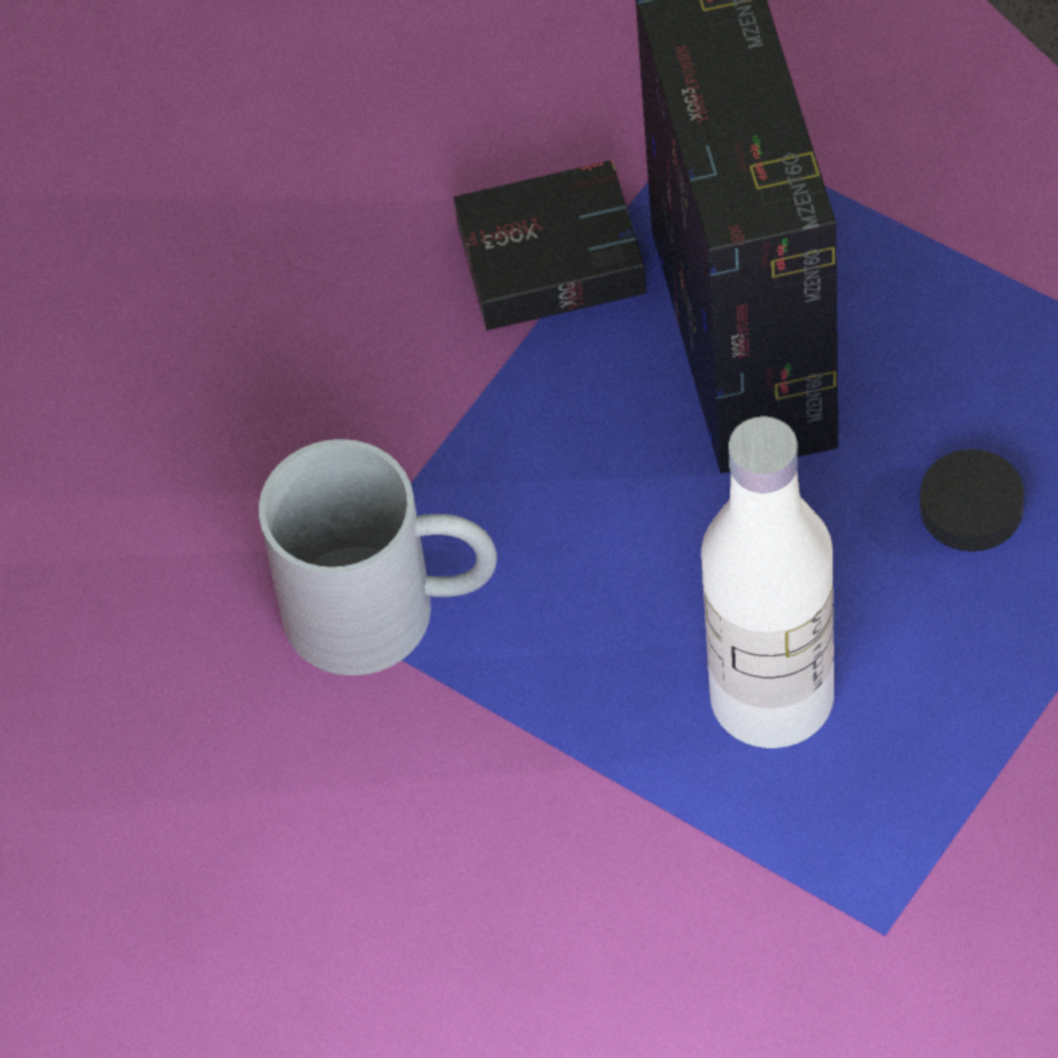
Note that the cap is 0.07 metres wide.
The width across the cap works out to 0.07 metres.
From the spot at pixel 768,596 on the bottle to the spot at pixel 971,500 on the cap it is 0.29 metres.
